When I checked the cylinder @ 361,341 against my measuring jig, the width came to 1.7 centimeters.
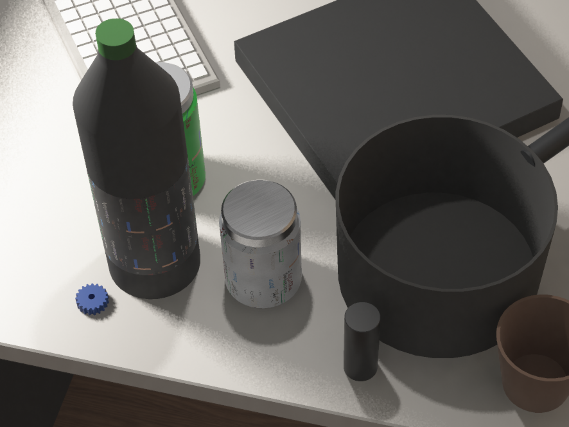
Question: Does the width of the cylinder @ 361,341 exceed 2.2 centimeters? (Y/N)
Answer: N

